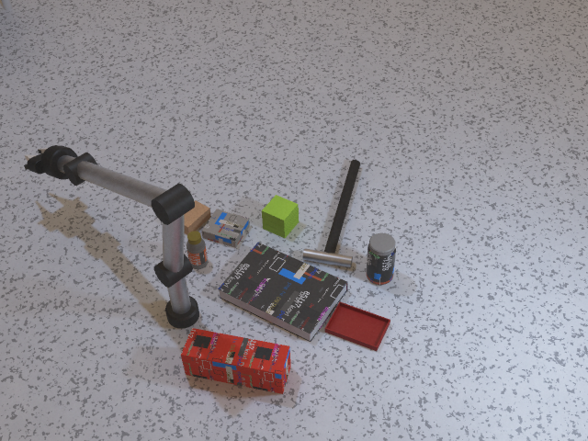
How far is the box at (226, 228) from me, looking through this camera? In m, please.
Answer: 1.83m
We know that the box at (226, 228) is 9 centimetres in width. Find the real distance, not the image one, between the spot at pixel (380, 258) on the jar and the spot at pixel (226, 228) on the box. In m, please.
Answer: 0.37m
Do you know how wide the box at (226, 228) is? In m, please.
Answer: 0.09m
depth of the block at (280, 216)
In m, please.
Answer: 1.71m
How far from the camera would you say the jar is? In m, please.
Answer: 1.58m
